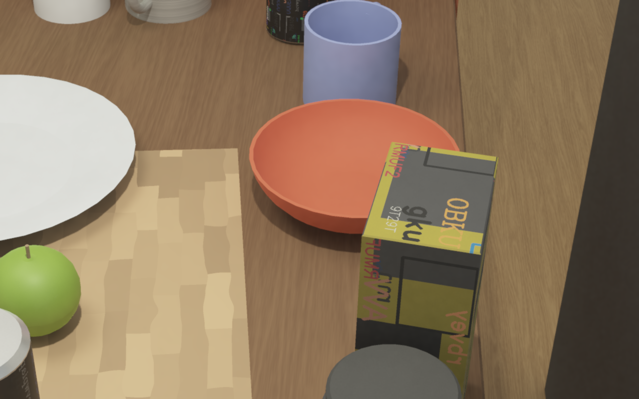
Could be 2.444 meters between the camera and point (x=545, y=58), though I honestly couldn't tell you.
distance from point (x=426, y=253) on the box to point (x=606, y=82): 0.831 meters
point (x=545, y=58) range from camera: 2.476 meters
